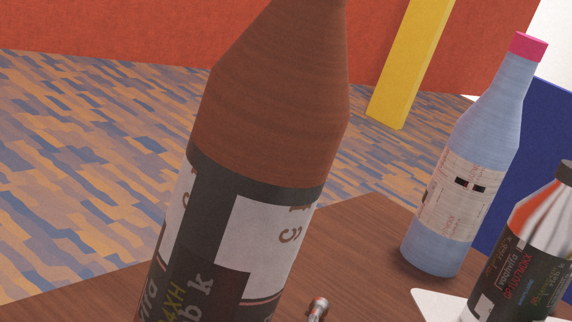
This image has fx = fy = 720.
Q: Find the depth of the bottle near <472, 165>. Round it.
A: 0.64 m.
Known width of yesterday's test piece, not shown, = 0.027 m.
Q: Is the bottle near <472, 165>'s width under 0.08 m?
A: Yes.
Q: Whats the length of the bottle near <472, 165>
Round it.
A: 0.23 m.
